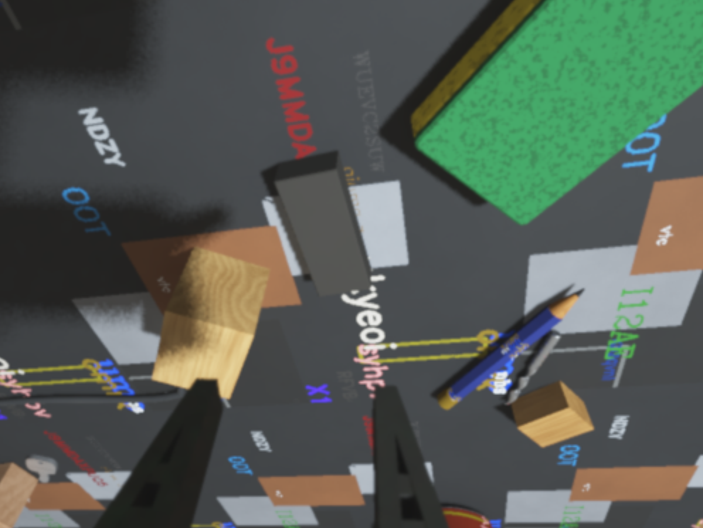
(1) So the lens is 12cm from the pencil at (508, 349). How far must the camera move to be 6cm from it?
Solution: 6cm
